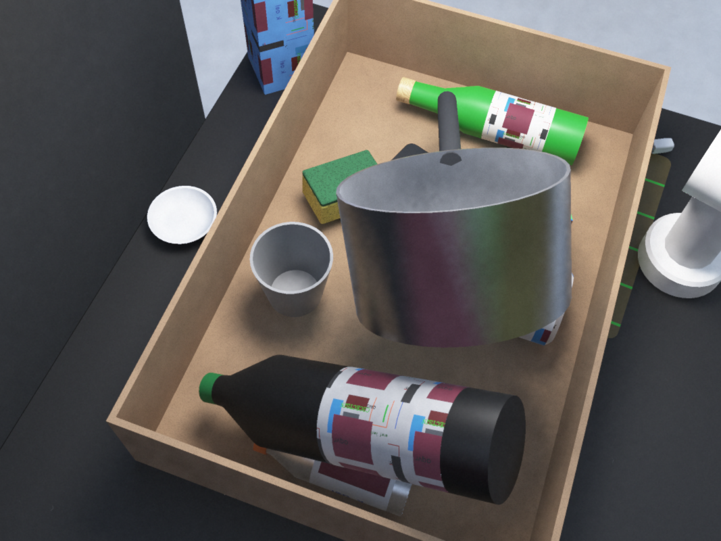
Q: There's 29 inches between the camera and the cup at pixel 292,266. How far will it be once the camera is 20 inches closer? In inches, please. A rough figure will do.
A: It works out to 9 inches.
